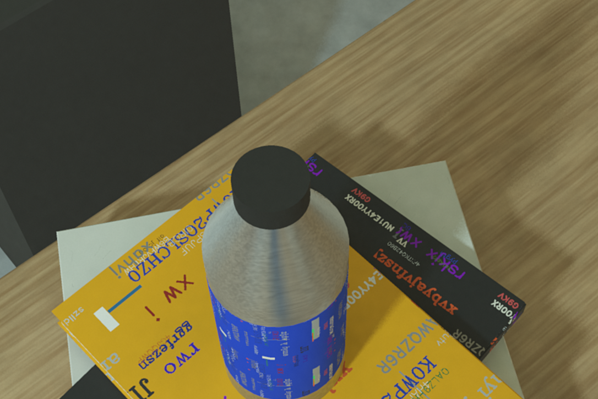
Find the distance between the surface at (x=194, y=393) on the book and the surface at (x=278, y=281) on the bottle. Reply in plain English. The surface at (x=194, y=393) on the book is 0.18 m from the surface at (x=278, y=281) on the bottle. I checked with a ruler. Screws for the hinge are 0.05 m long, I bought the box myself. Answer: 0.18 m
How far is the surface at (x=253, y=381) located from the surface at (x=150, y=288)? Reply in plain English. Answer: 0.124 m
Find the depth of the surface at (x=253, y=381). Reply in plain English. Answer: It's 0.666 m away.
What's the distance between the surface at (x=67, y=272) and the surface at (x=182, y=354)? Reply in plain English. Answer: Straight line: 0.13 m.
